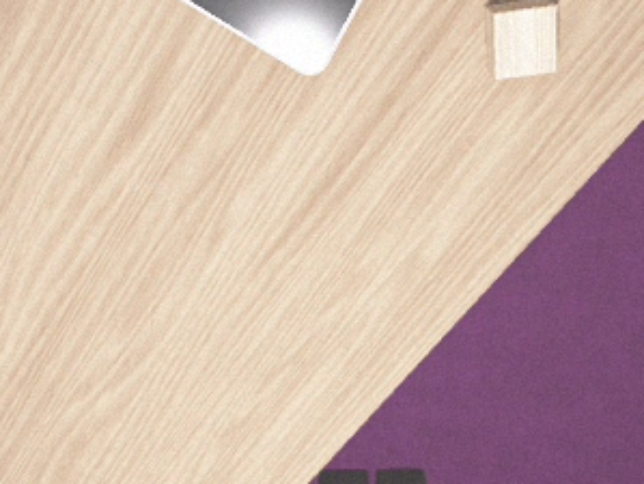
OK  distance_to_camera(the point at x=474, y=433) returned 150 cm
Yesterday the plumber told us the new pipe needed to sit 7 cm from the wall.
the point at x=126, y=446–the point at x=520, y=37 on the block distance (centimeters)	41
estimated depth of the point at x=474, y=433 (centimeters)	150
